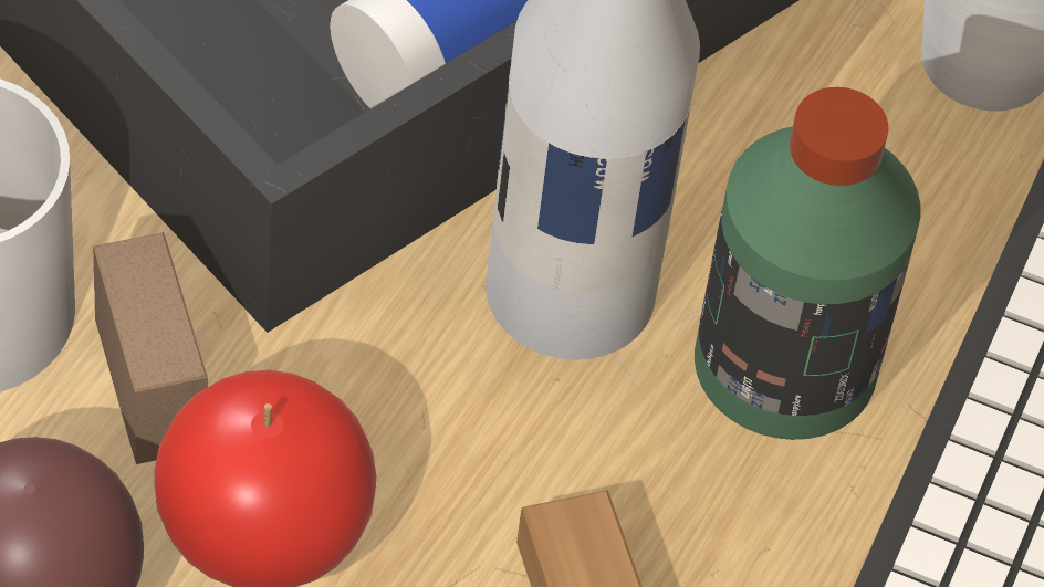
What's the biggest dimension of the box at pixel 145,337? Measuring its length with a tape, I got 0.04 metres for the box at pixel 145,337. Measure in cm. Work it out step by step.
True span = 4.0 cm (as stated)
So the length is 4.0 cm.
